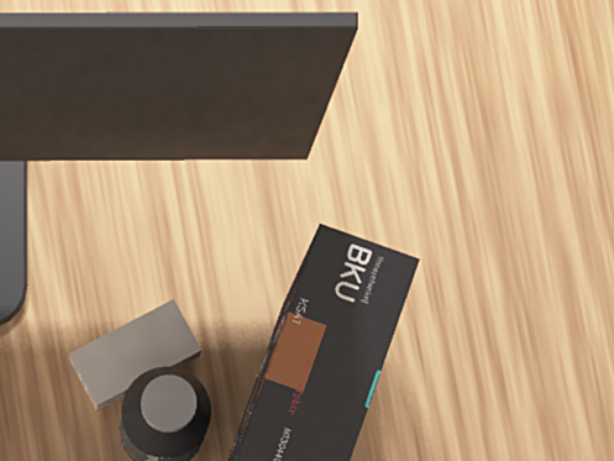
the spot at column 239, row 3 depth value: 1.94 m
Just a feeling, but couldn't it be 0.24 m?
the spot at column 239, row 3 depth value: 1.94 m
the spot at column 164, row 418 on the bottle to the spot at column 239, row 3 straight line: 0.31 m
